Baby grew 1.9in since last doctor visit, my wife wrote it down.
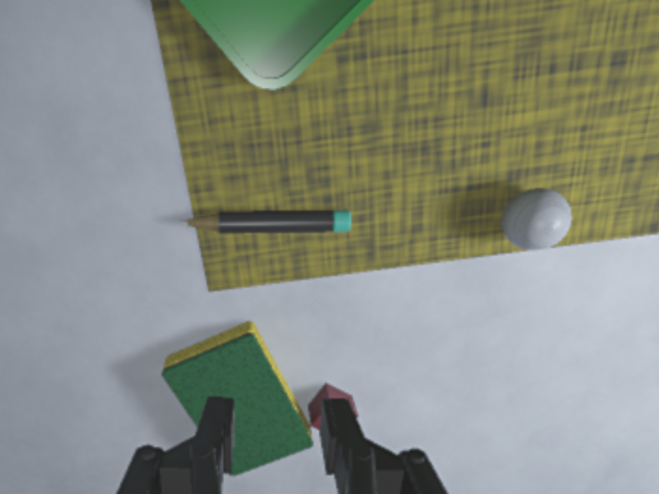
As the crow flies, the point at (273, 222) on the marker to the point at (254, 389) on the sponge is 5in.
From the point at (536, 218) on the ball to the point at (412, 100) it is 4.1in.
